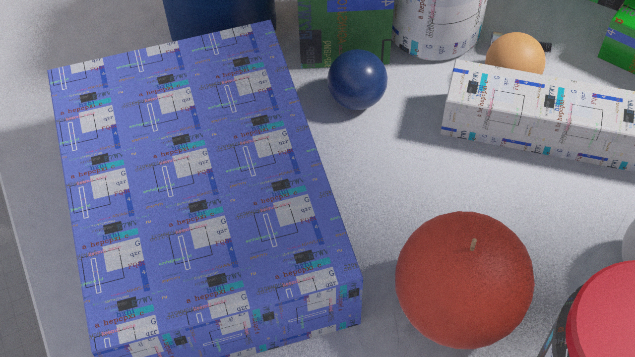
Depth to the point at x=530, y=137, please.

23.6 inches

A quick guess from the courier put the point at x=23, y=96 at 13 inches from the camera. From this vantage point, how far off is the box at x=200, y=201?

20.4 inches

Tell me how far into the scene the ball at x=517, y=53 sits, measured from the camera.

24 inches

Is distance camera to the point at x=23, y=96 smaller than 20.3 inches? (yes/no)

no

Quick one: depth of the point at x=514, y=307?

19.2 inches

